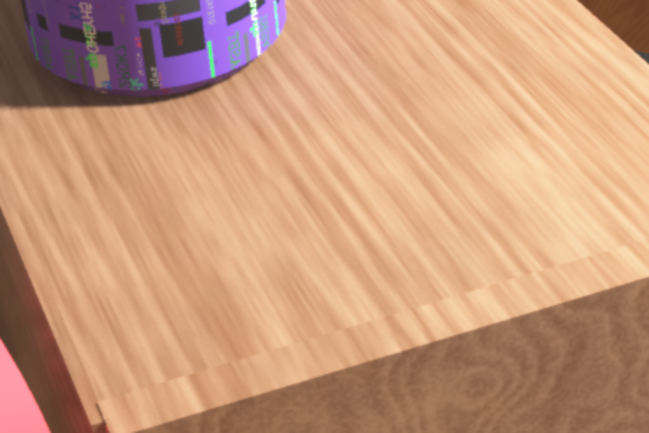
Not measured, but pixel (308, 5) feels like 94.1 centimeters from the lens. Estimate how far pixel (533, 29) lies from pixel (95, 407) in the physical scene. 22 centimeters.
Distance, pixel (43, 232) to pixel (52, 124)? 5.9 centimeters.
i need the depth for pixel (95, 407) 42.4 centimeters.
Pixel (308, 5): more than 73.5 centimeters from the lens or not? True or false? False.
